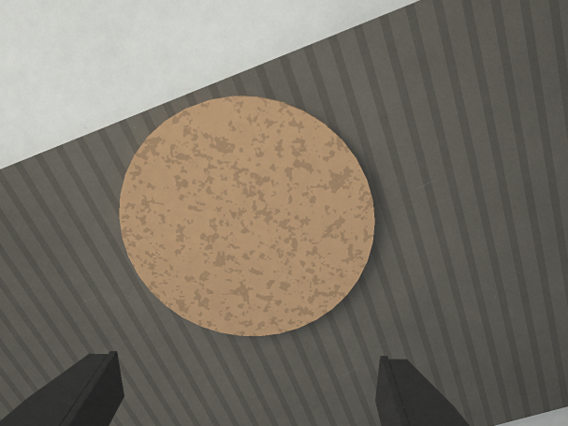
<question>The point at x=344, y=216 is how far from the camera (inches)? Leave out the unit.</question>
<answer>6.5</answer>
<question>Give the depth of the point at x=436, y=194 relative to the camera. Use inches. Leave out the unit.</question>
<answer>6.5</answer>
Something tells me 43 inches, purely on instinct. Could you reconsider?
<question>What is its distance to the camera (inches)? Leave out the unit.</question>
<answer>6.5</answer>
